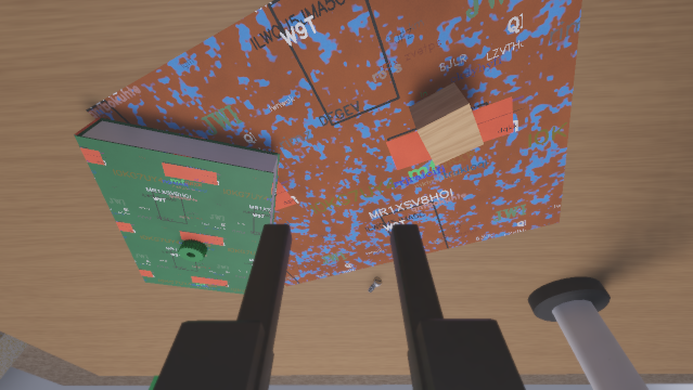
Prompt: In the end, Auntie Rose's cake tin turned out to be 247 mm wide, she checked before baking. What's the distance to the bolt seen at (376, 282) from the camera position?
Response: ~354 mm

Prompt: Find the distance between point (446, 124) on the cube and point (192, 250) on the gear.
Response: ~247 mm

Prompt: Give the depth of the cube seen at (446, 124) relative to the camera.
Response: ~175 mm

